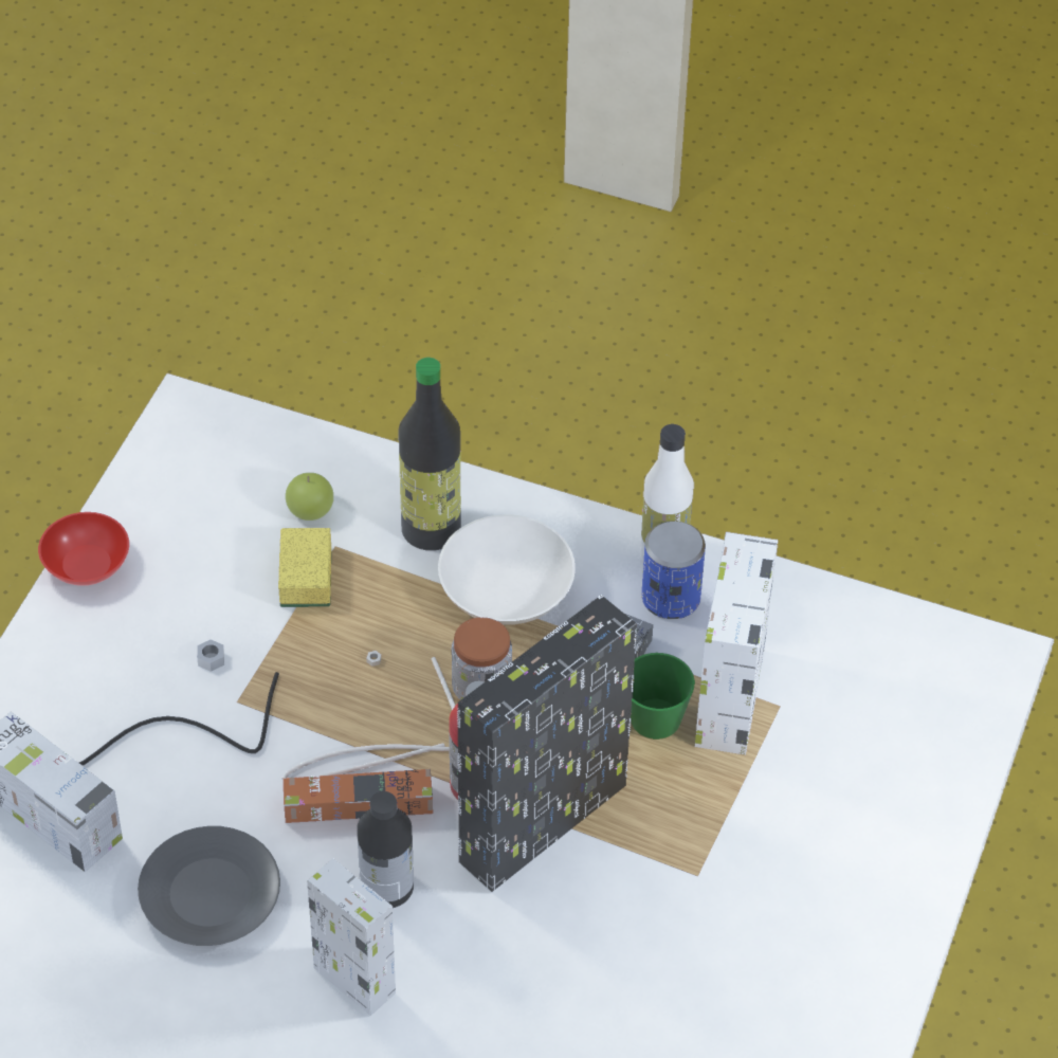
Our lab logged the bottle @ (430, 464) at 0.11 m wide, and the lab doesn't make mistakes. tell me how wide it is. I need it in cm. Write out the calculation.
True span = 11.0 cm (your figure)
There's nothing to calculate: the width is 11.0 cm.
